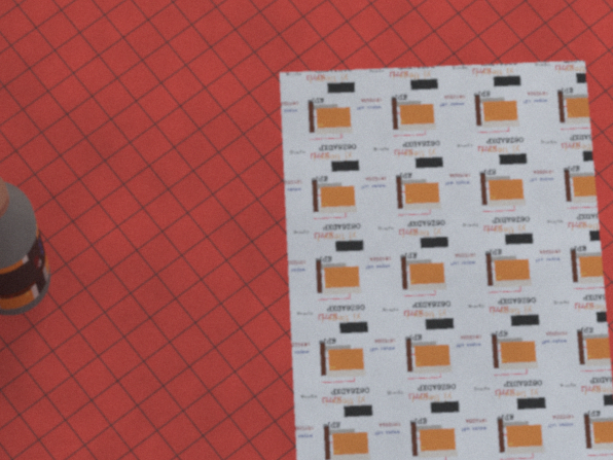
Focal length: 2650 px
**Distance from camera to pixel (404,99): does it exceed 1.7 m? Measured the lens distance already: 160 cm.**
no

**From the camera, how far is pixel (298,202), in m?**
The camera is 1.58 m from pixel (298,202).

